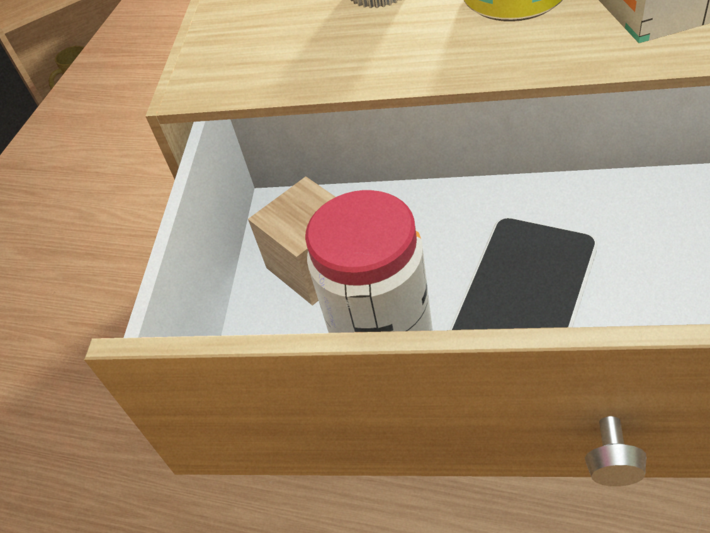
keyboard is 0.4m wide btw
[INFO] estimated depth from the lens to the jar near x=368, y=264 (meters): 0.38
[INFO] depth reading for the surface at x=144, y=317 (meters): 0.396
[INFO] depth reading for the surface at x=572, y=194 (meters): 0.546
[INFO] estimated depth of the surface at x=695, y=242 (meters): 0.502
